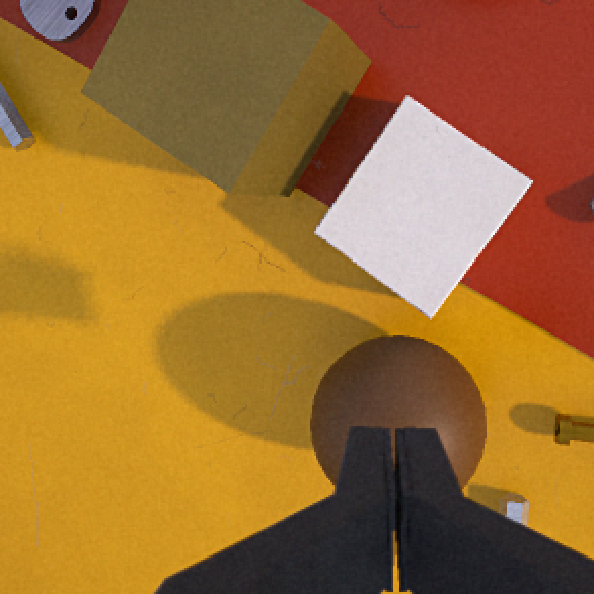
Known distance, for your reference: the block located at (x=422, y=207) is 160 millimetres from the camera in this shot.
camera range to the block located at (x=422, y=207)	160 millimetres
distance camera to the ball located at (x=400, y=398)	150 millimetres
